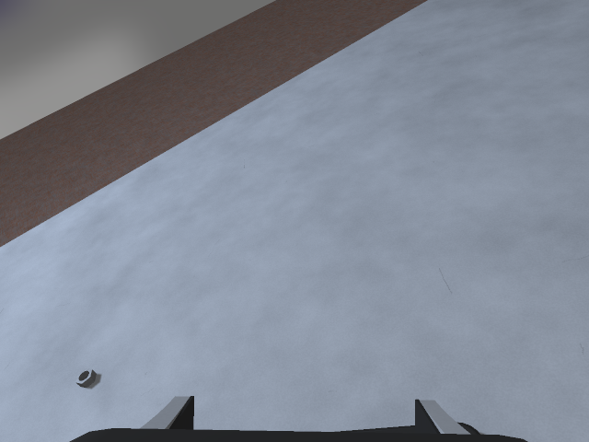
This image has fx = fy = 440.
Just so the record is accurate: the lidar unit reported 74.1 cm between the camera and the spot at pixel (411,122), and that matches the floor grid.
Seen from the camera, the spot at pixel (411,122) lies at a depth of 74.1 cm.
